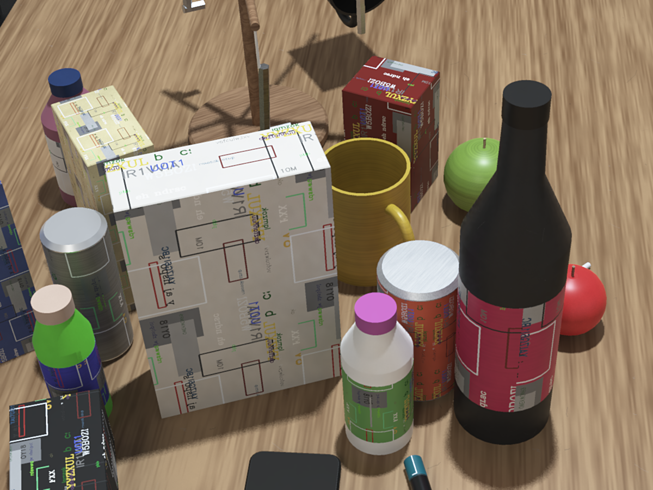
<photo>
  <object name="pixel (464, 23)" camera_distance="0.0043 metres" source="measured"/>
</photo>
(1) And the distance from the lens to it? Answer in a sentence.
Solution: It looks closer to 1.329 metres, so I'd double-check that 0.0043 metres.
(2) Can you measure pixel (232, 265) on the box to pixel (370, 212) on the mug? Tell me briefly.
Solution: 0.173 metres or so.
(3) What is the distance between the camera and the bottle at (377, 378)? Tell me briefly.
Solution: 0.81 metres, roughly.
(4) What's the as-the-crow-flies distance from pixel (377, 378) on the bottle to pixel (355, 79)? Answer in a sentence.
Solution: My estimate is 0.334 metres.
